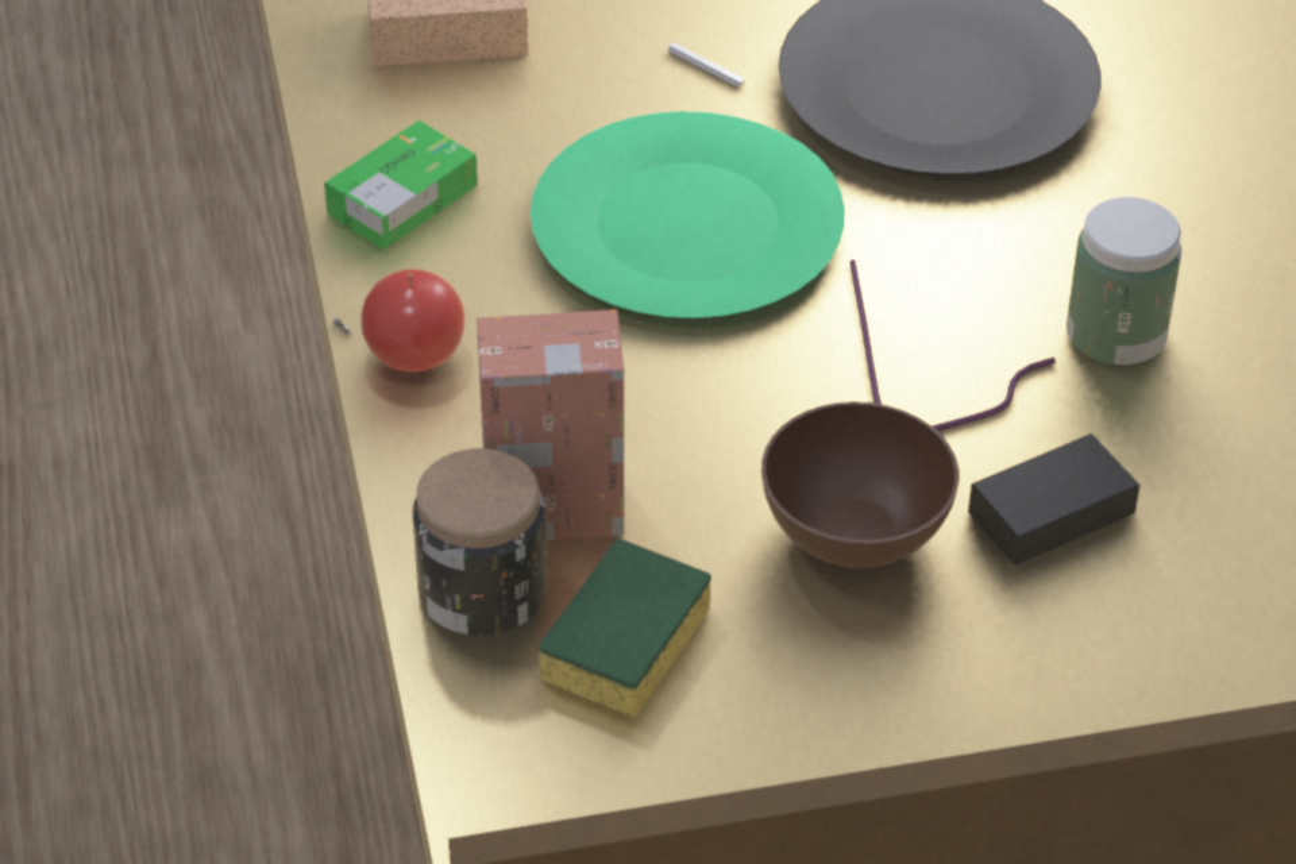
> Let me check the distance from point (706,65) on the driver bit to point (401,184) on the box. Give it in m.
0.3
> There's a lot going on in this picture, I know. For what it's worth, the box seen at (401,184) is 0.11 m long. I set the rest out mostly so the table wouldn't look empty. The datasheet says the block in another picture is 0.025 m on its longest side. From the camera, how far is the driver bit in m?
2.42
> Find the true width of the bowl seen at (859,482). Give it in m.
0.13
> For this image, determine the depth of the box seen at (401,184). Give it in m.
2.28
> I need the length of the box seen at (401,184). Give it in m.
0.11
